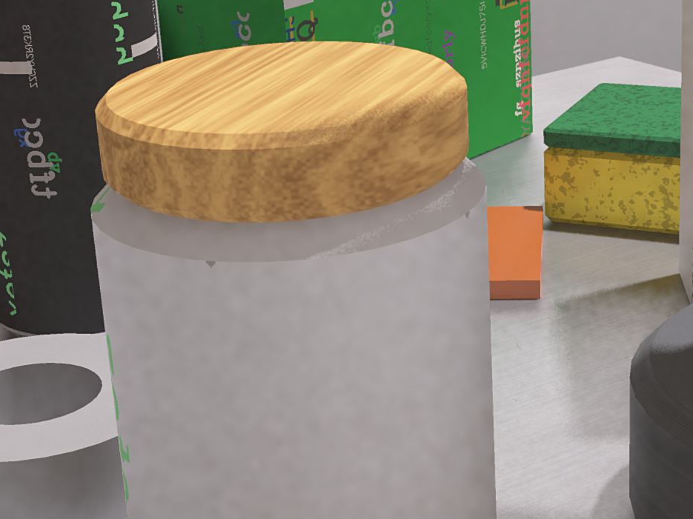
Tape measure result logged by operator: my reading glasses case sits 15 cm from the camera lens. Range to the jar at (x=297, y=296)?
26.5 cm.

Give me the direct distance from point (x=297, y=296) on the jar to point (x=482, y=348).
4.4 cm.

